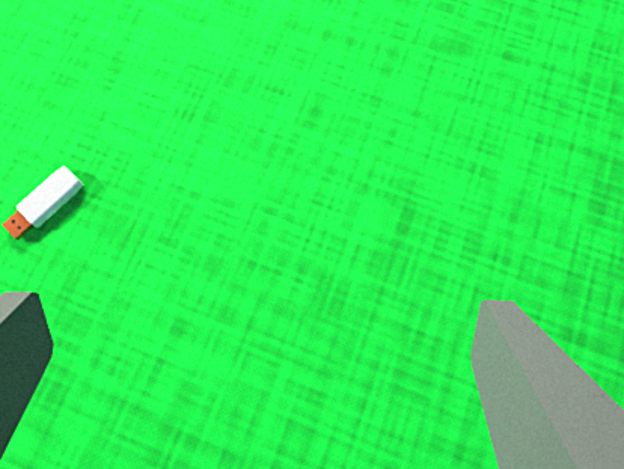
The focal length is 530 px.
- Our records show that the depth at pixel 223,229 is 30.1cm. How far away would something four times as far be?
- 120.4cm
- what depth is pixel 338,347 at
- around 28.8cm
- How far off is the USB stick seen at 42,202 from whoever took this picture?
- around 29.4cm
